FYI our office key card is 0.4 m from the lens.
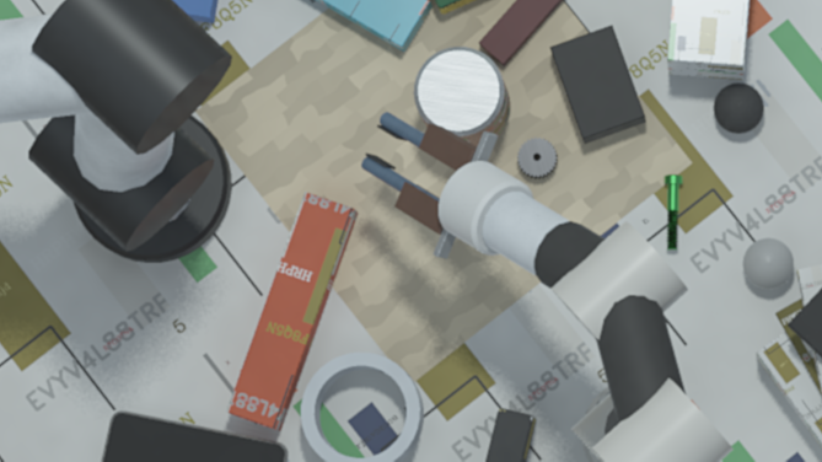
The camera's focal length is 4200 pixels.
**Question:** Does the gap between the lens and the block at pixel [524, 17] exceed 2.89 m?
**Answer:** Yes

